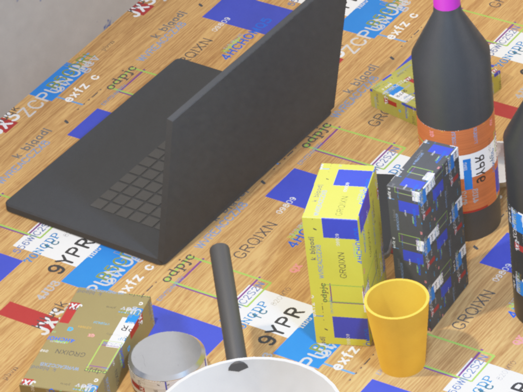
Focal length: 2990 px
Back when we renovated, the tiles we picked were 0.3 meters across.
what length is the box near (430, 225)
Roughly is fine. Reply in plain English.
The span of the box near (430, 225) along its longest direction is 0.2 meters.
